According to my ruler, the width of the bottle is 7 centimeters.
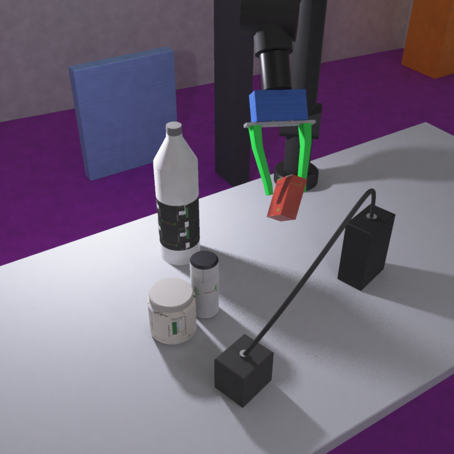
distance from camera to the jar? around 83.8 centimeters
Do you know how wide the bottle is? 7 centimeters
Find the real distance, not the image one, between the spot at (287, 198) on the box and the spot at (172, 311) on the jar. around 23 centimeters
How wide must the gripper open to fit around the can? around 4.2 centimeters
